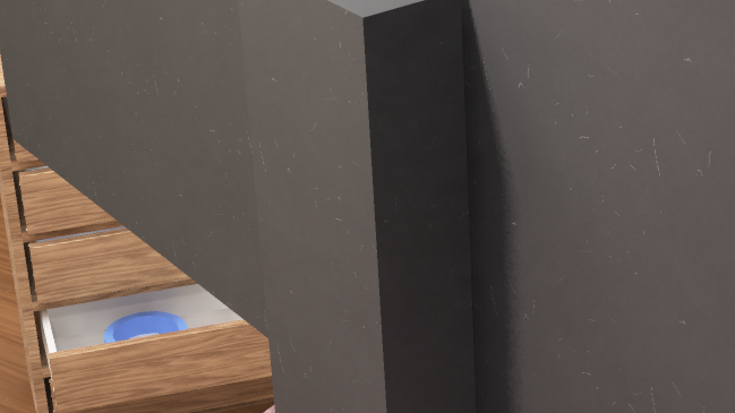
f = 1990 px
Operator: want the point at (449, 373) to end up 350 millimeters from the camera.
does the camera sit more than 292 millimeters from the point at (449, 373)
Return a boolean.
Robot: True
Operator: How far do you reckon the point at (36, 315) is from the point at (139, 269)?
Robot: The segment joining the point at (36, 315) and the point at (139, 269) has a length of 217 millimeters.
